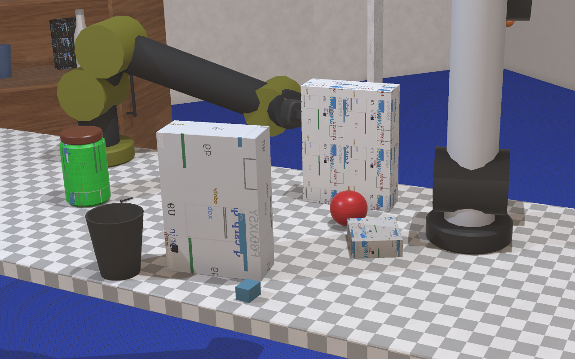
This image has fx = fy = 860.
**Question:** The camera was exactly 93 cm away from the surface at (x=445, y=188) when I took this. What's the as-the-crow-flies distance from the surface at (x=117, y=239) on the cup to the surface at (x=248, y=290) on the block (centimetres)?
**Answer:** 14.8 cm.

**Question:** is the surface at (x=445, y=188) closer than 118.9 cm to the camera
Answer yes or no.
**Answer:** Yes.

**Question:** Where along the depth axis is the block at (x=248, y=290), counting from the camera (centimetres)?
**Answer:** 84.3 cm.

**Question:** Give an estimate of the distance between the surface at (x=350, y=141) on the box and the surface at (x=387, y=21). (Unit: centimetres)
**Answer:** 294 cm.

